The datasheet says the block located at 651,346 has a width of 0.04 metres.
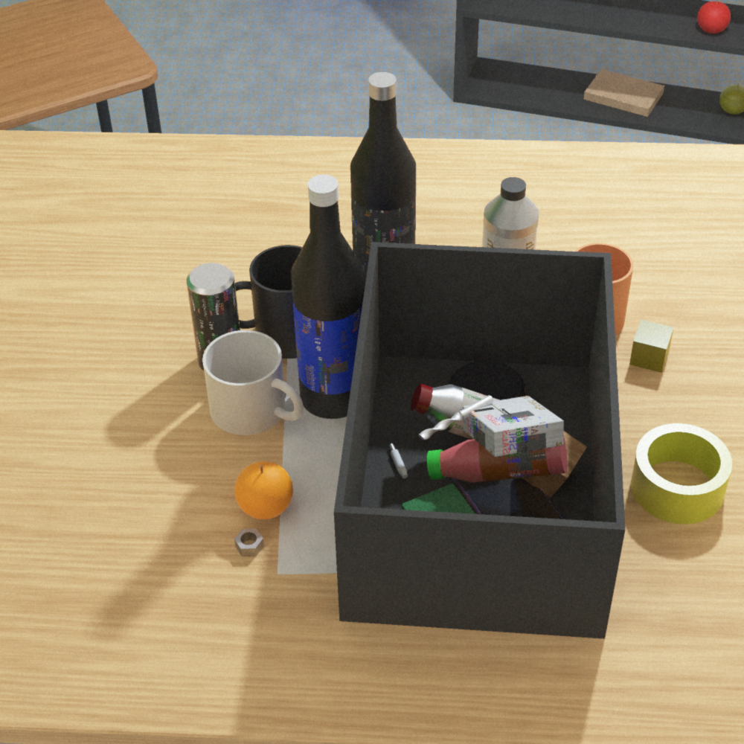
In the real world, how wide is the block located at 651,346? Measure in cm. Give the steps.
Physical size = 4.0 cm, as given
Answer: 4.0 cm
